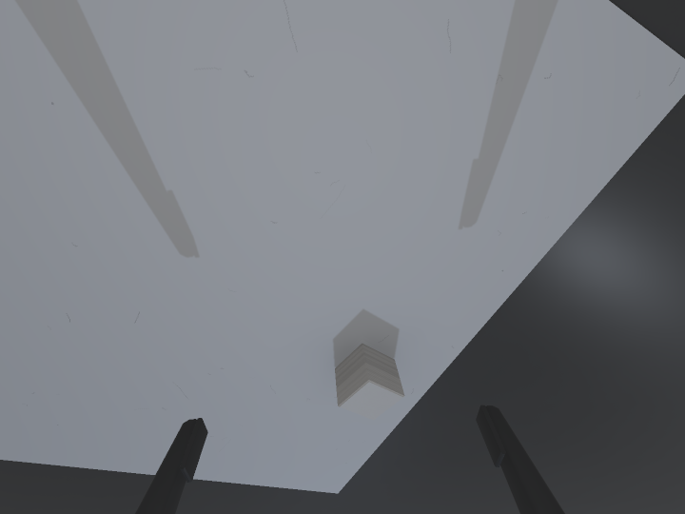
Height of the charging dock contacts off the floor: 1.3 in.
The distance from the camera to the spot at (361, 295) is 6 in.
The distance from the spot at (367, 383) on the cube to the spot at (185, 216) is 4 in.
